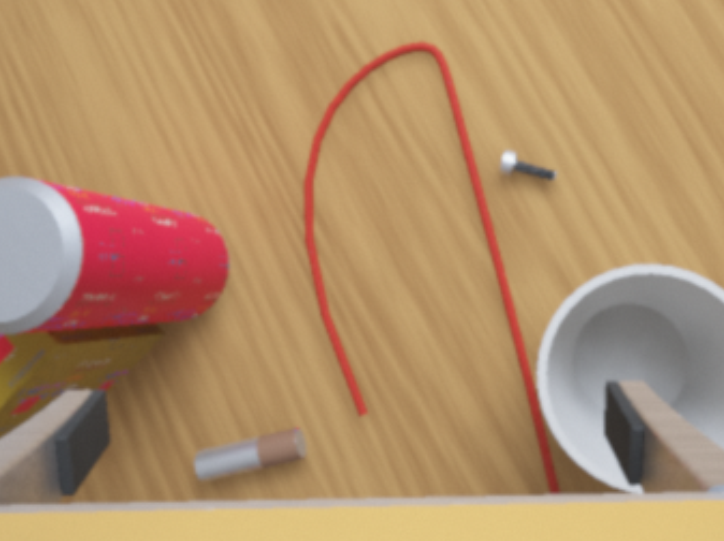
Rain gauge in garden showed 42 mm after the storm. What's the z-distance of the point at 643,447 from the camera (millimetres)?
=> 146
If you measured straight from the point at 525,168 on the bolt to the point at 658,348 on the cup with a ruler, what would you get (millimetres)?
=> 99
